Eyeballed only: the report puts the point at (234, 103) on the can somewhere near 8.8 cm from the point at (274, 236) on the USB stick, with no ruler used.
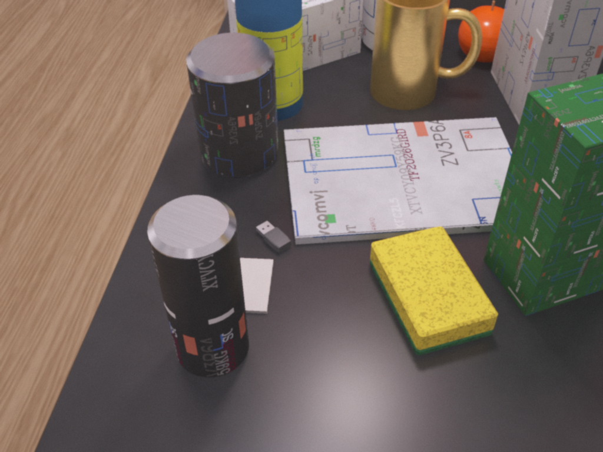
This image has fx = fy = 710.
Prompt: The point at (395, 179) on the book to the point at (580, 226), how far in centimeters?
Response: about 19.2 cm

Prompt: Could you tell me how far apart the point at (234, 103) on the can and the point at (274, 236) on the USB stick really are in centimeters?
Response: about 11.5 cm

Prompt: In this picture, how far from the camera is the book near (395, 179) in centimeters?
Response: about 63.3 cm

